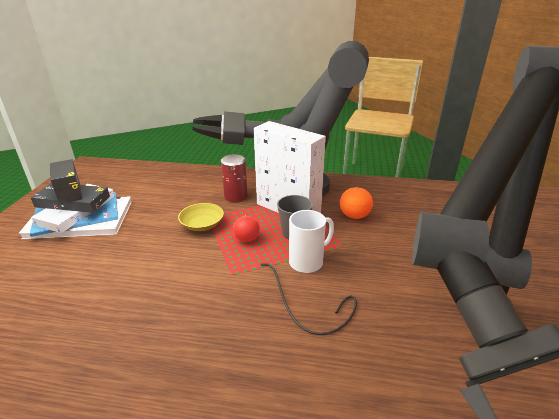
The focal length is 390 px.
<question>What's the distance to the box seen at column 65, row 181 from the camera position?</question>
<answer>It's roughly 92 centimeters from the lens.</answer>
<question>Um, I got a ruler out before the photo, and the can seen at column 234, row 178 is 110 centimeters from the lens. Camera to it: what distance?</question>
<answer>The camera is 110 centimeters from the can seen at column 234, row 178.</answer>
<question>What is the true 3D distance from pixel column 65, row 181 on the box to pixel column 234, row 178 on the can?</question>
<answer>42.4 centimeters</answer>
